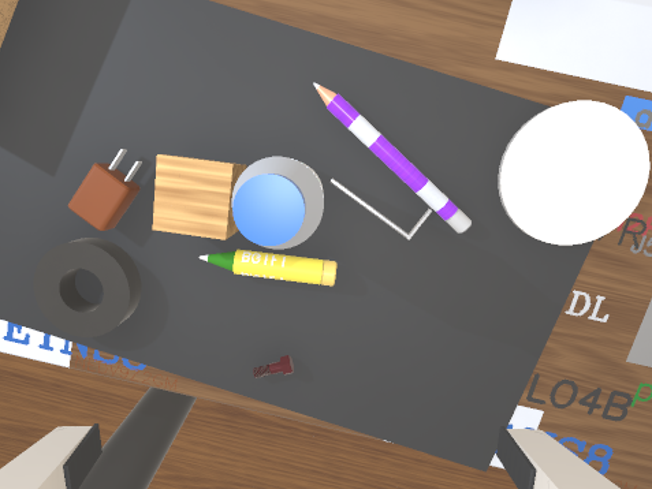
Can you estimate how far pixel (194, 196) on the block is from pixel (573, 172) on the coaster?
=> 24.1 cm
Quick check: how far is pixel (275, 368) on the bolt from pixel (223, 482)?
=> 118.5 cm
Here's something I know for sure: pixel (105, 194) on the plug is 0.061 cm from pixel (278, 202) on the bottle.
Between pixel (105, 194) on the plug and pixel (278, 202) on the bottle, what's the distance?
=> I think there's been a mix-up: it looks like 15.7 cm, not 0.061 cm.
